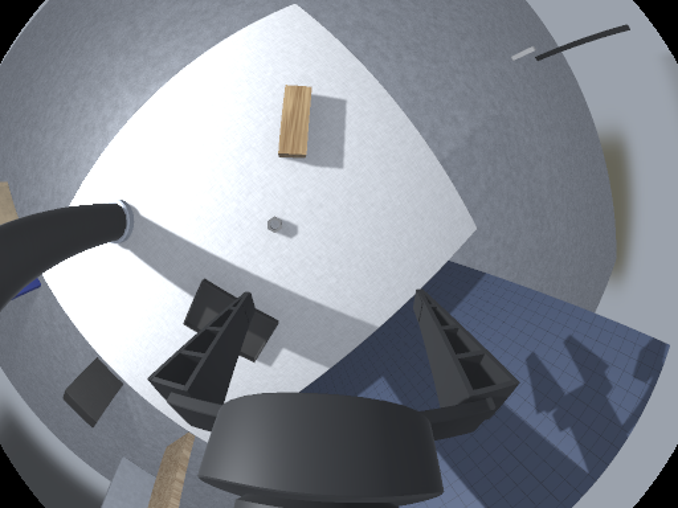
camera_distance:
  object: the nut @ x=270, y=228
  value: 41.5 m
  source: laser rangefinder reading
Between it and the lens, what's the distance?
It looks closer to 41.5 centimetres, so I'd double-check that 41.5 m.

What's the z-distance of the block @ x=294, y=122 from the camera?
Approx. 37.4 centimetres

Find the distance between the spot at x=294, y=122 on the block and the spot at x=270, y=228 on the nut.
Approx. 19.3 centimetres

